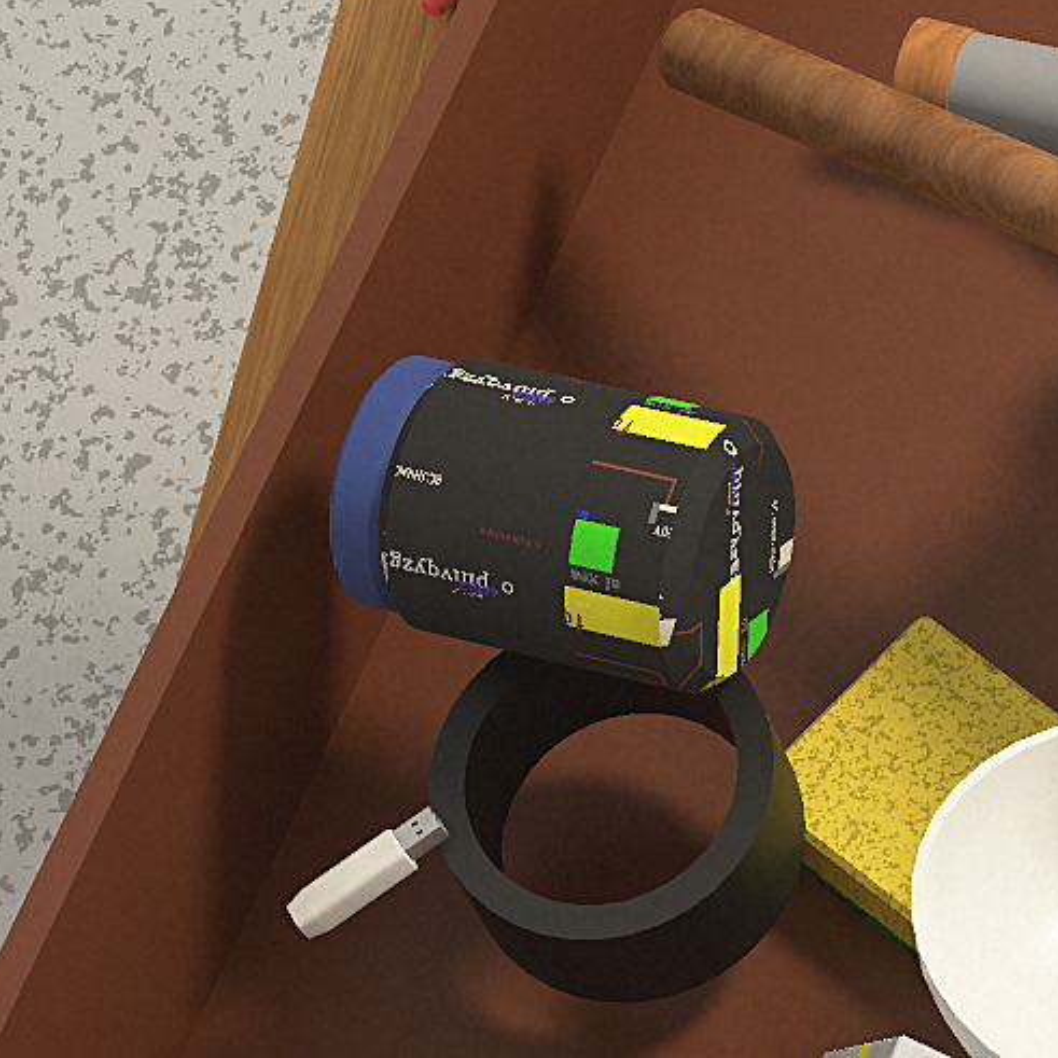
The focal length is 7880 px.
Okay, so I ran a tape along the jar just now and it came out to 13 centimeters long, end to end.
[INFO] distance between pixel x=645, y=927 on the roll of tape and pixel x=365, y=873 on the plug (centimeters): 8
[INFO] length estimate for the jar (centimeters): 13
